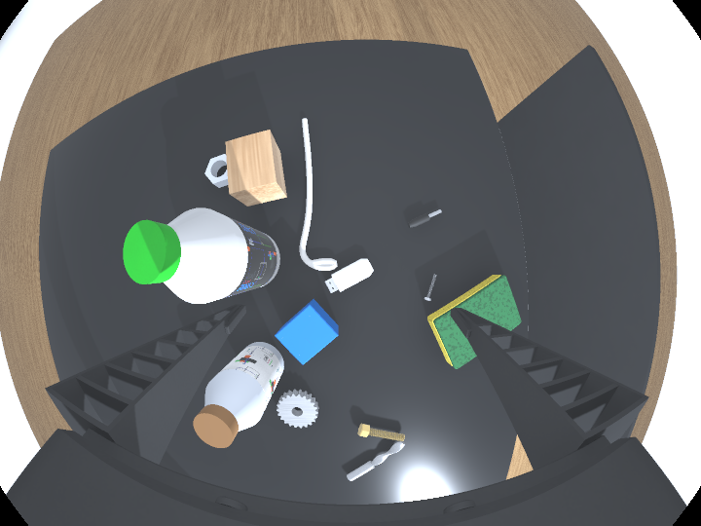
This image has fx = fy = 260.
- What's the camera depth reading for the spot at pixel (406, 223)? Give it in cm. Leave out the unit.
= 27.7
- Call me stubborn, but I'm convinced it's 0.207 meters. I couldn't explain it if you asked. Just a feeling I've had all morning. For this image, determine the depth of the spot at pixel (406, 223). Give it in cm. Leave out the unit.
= 27.7
